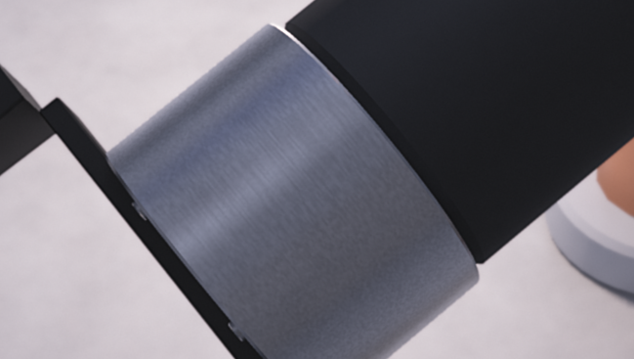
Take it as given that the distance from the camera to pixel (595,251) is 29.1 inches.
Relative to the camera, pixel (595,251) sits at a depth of 29.1 inches.
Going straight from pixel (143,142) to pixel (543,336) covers 18.7 inches.
